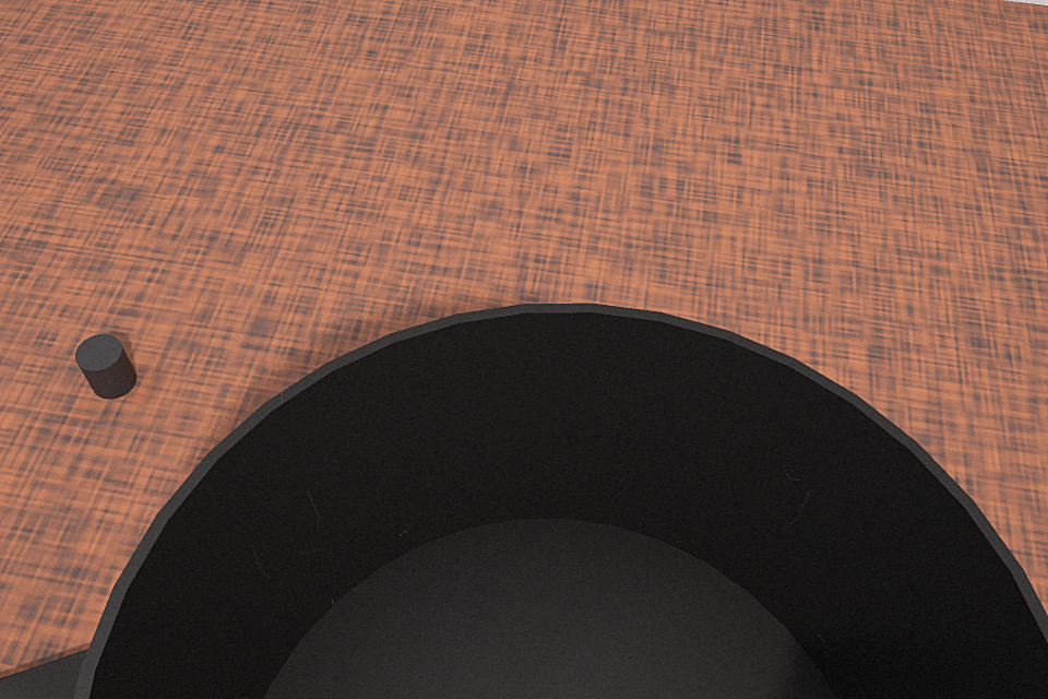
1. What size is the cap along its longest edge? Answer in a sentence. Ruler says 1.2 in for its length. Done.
The true length of the cap, not its pixel size, is 1.2 in.
